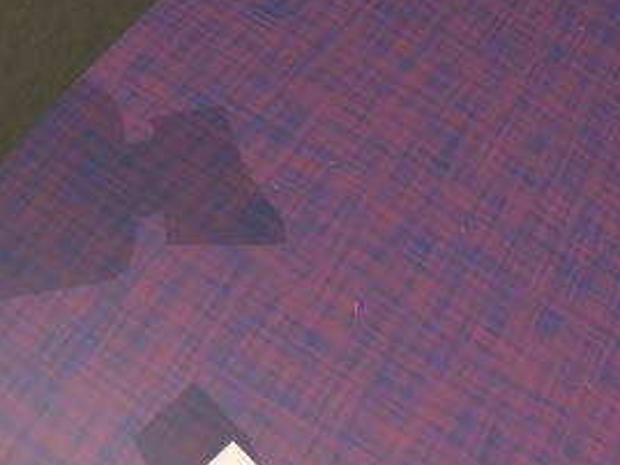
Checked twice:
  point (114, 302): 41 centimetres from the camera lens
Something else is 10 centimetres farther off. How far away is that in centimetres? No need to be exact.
51
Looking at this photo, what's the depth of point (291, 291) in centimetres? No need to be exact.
43
